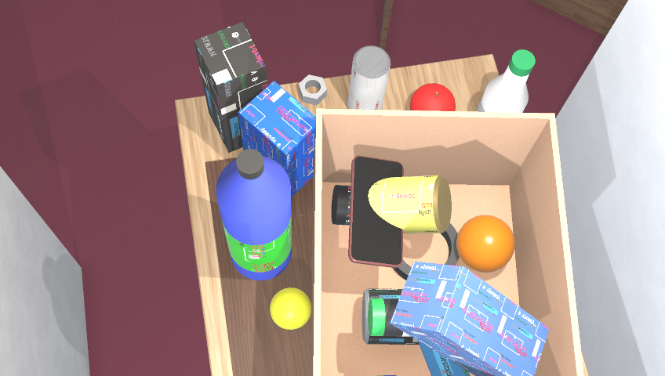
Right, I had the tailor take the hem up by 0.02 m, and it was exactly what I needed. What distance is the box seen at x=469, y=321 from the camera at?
0.922 m
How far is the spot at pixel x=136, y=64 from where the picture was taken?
2.158 m
